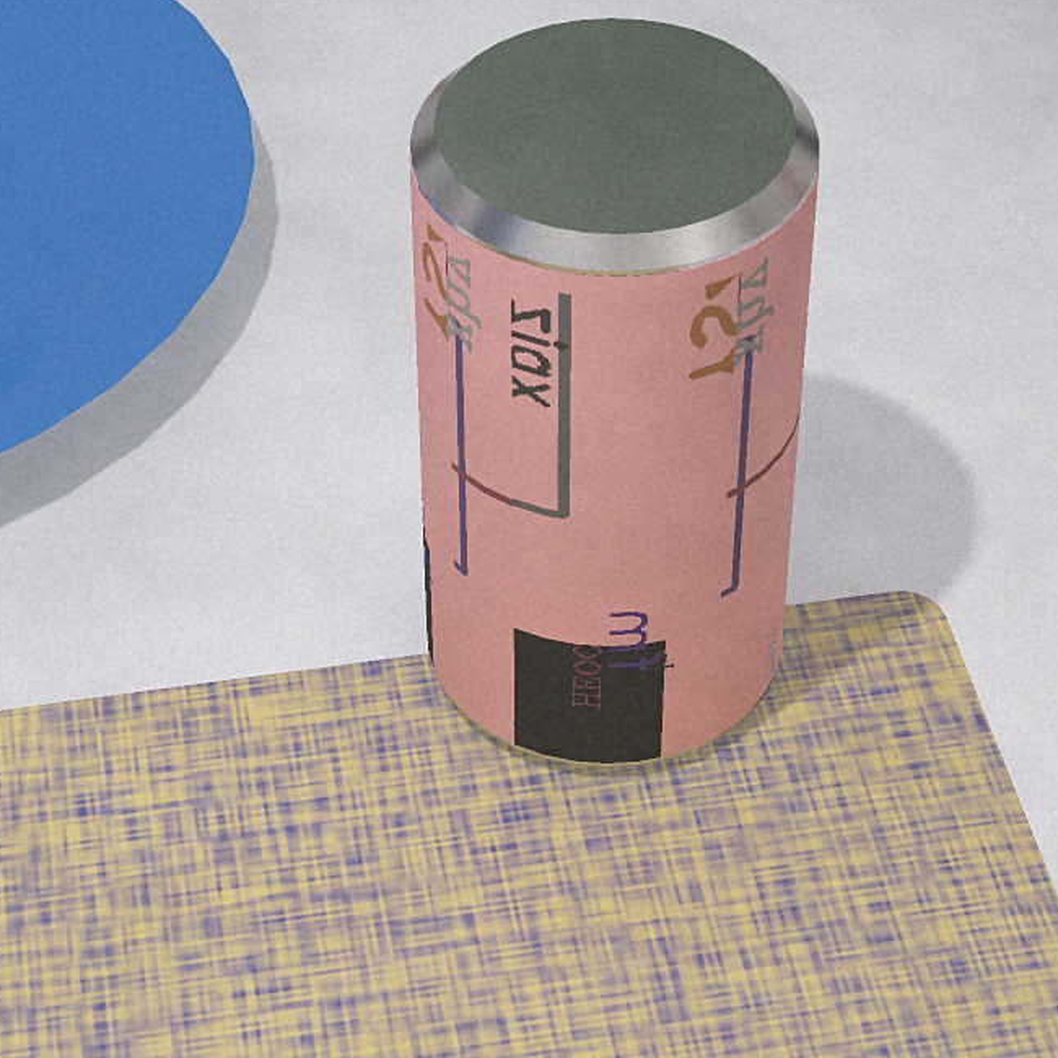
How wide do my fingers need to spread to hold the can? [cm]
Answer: About 6.4 cm
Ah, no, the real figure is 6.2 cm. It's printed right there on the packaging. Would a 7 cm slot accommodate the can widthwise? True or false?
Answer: True
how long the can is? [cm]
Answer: About 12.8 cm
